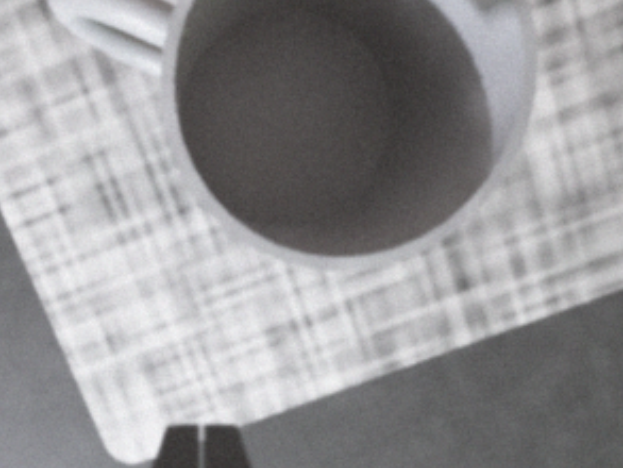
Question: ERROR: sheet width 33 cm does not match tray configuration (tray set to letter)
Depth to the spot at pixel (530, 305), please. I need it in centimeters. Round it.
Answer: Close to 24 cm.

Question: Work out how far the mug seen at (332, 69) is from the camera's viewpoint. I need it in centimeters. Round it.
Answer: 21 cm, roughly.

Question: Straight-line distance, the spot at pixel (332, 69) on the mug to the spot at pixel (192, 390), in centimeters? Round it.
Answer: Approximately 13 cm.

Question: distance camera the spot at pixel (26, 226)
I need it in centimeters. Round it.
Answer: 20 cm.

